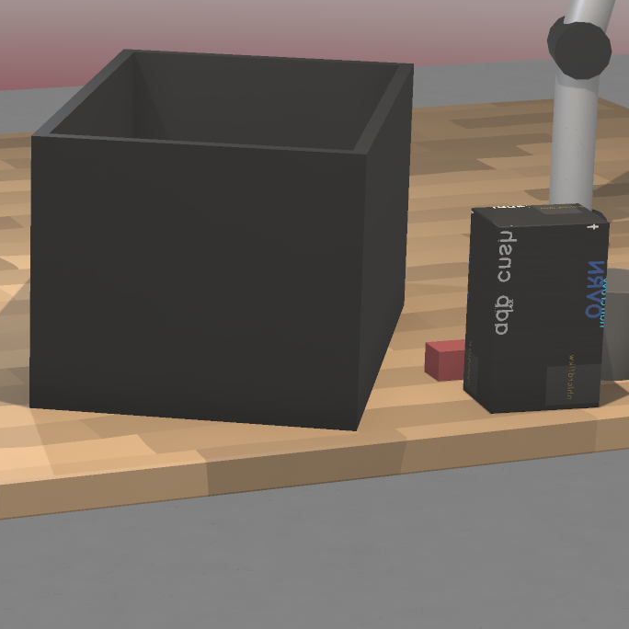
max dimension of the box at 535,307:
16 centimeters.
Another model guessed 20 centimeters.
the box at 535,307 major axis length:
16 centimeters.
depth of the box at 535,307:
233 centimeters.
